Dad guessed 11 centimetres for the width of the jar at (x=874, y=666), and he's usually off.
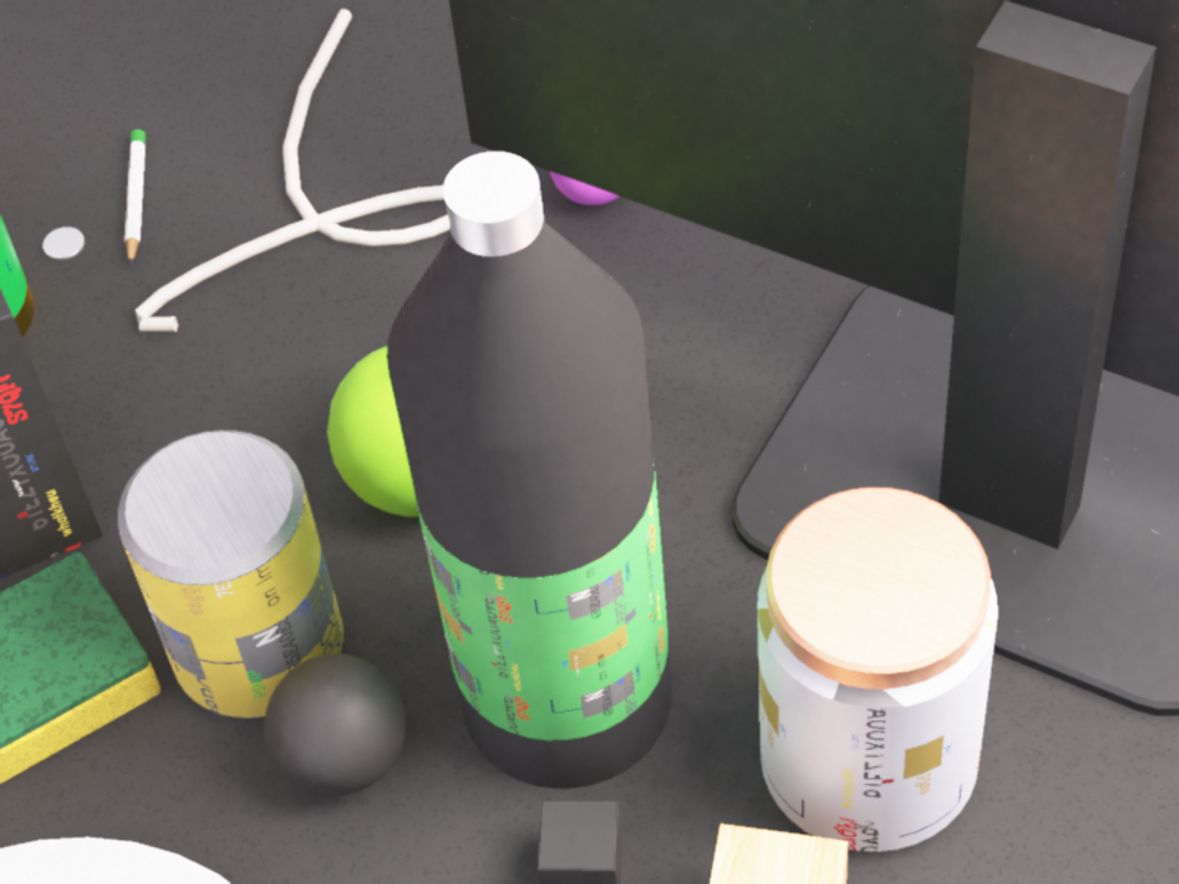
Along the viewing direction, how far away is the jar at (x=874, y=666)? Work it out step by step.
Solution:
Physical span ≈ 8.4 cm
Edges: (759, 669), (989, 669)
Span in the image = 989 - 759 = 230 px
Focal length ≈ 2380 px
Distance = focal length * physical span / span in the image = 2380 * 8.4 / 230 = 86.9 cm
